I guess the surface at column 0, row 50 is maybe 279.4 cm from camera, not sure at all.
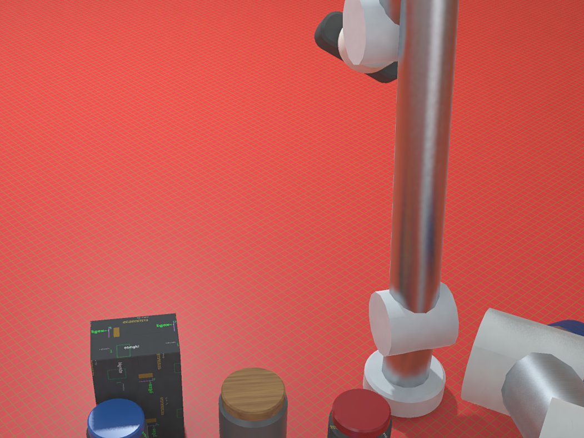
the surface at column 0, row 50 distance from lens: 201.9 cm
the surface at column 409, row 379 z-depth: 115.8 cm
